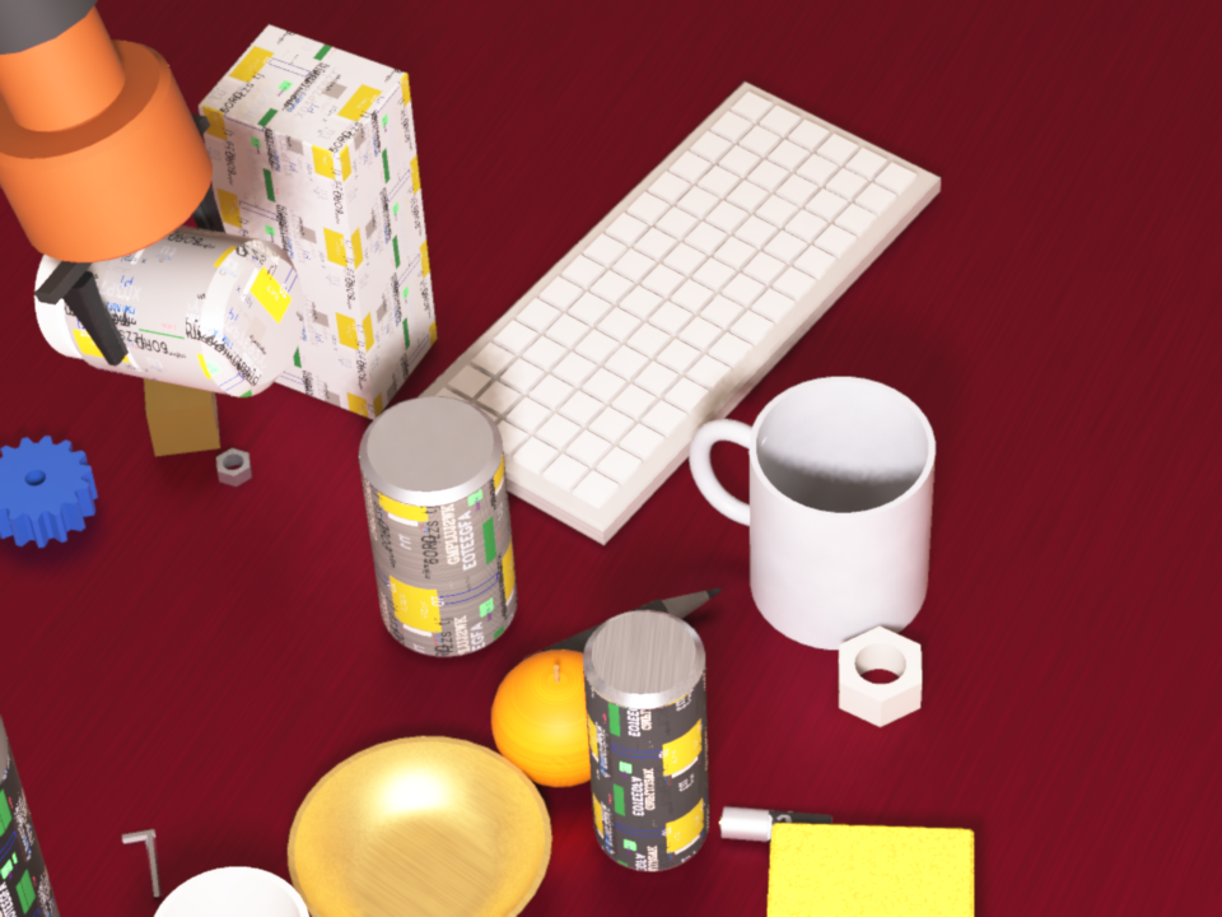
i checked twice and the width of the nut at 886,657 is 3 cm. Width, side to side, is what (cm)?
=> 3
